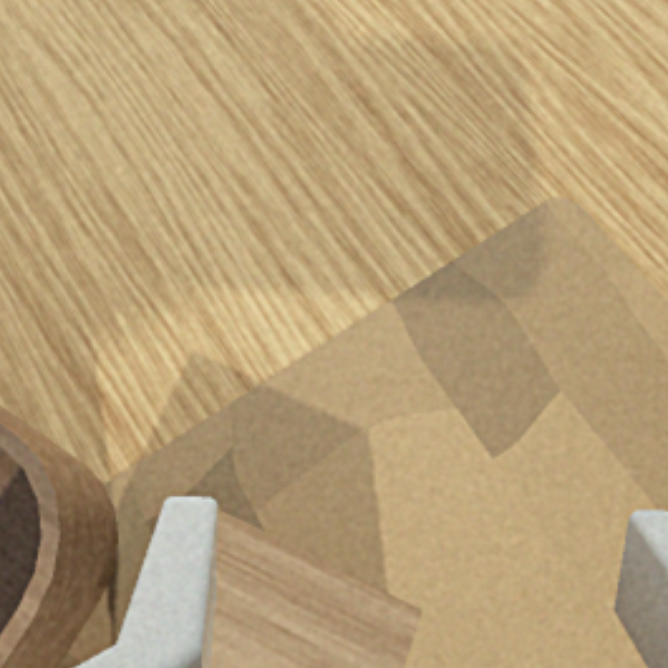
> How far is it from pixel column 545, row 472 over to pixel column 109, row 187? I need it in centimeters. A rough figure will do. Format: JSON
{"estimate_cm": 18}
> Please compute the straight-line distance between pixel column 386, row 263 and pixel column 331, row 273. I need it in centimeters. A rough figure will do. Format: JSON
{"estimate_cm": 2}
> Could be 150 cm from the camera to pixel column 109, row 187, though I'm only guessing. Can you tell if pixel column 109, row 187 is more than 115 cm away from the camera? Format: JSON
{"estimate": false}
